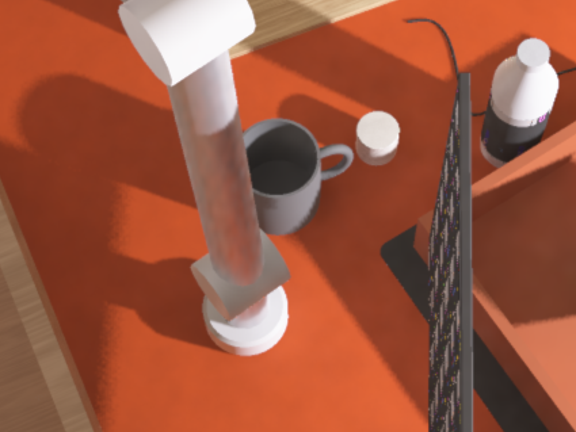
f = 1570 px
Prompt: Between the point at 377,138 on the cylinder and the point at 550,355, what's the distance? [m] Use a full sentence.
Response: A straight line from the point at 377,138 on the cylinder to the point at 550,355 would be 0.28 m long.

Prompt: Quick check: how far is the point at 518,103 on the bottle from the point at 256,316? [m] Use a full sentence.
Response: The straight-line distance between the point at 518,103 on the bottle and the point at 256,316 is 0.33 m.

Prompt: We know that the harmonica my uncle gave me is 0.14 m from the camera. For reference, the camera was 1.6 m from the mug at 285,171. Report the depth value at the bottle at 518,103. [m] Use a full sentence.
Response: Measured from the camera, the bottle at 518,103 is 1.47 m away.

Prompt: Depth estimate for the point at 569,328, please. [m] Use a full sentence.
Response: Along the camera's viewing axis, the point at 569,328 is 1.53 m out.

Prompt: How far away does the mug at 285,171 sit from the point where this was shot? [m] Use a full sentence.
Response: The z-distance from the camera to the mug at 285,171 is 1.6 m.

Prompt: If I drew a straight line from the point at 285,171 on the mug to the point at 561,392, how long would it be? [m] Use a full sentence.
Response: Measured in 3D, the distance from the point at 285,171 on the mug to the point at 561,392 is 0.35 m.

